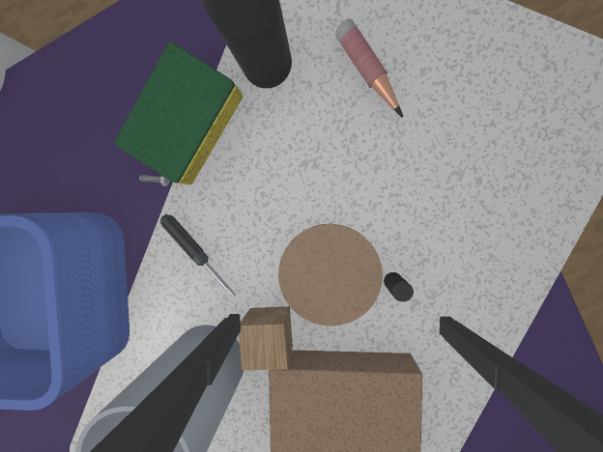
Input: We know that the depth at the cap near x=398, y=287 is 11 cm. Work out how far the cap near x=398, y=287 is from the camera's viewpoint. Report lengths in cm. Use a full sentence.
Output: The camera is separated from the cap near x=398, y=287 by 11 cm.
